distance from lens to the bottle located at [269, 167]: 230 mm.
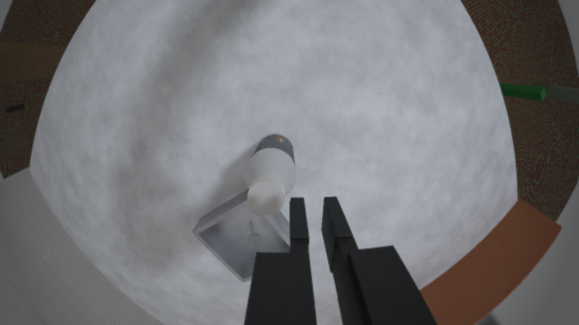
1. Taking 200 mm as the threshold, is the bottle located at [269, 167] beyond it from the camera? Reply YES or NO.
YES
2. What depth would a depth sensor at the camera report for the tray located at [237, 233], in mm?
~438 mm
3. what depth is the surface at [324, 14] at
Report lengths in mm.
~312 mm
